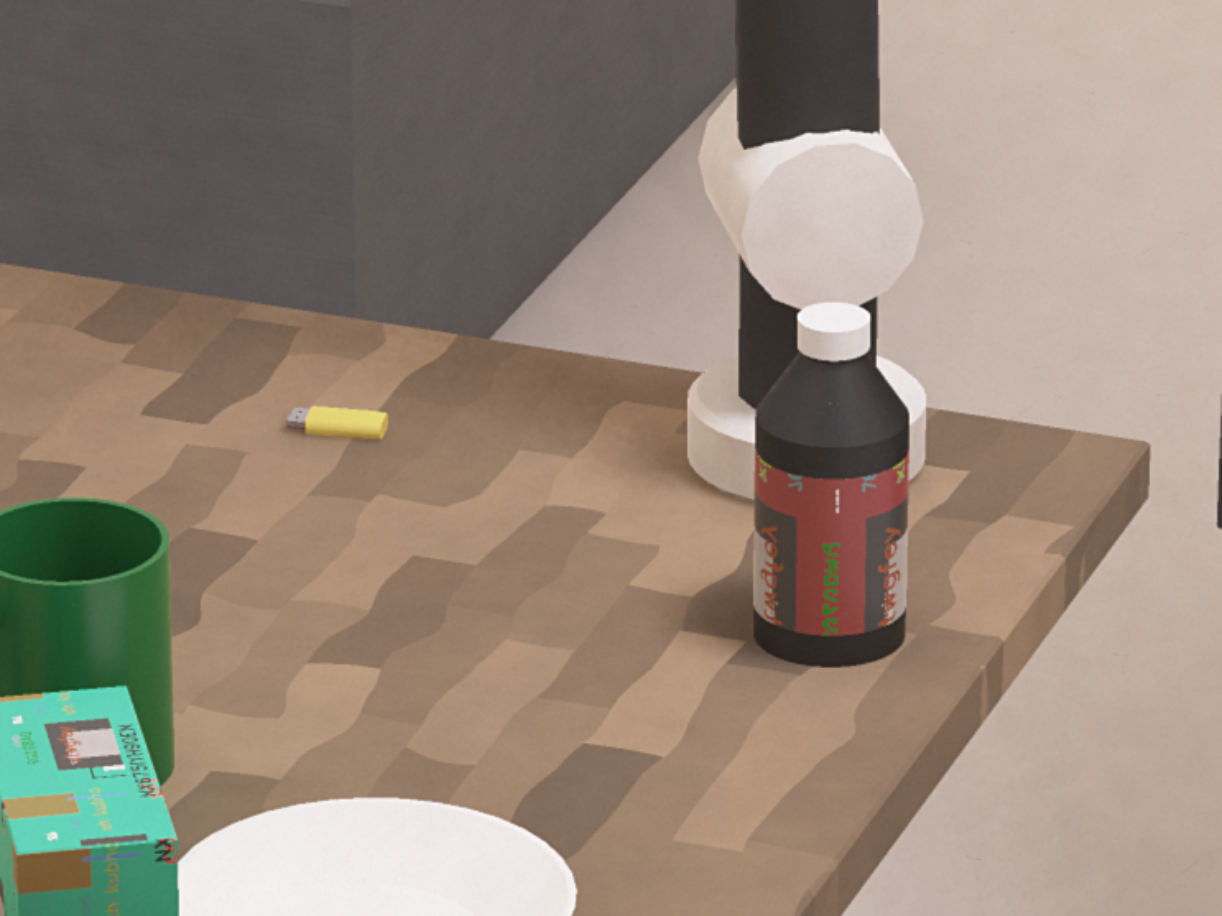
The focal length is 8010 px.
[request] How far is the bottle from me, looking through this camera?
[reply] 3.32 m
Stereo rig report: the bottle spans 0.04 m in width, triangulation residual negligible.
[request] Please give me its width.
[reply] 0.04 m
